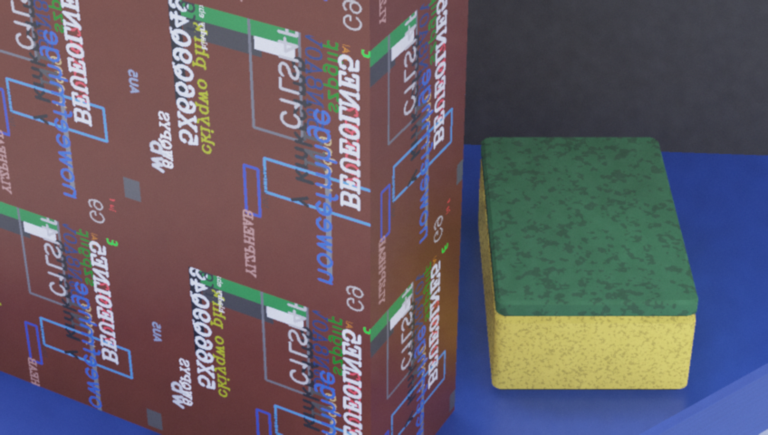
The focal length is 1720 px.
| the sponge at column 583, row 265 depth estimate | 0.525 m. |
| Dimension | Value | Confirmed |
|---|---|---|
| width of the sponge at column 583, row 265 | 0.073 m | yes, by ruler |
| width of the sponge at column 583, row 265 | 0.073 m. |
